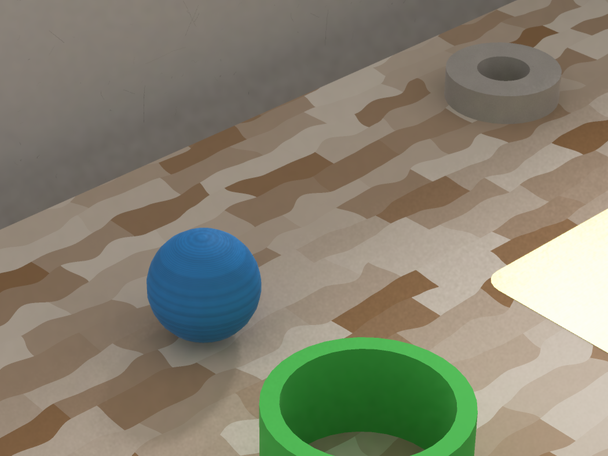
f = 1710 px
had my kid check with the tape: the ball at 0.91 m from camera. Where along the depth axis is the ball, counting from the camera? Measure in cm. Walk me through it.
Distance from the camera ~ 91.0 cm, as given
No estimate is needed, so the answer is 91.0 cm.
